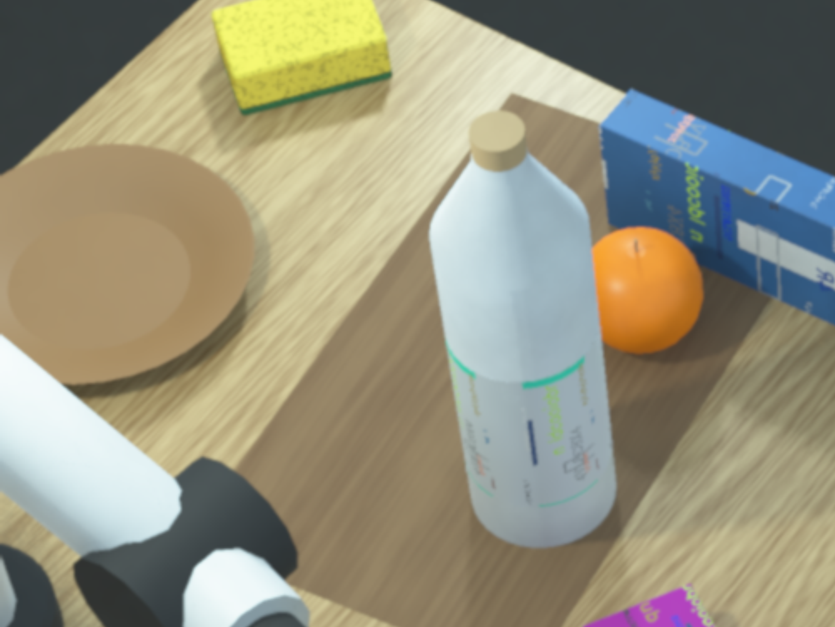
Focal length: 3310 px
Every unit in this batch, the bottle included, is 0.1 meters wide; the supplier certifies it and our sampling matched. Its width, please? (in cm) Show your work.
Physical span = 10.0 cm, as given
There's nothing to calculate: the width is 10.0 cm.
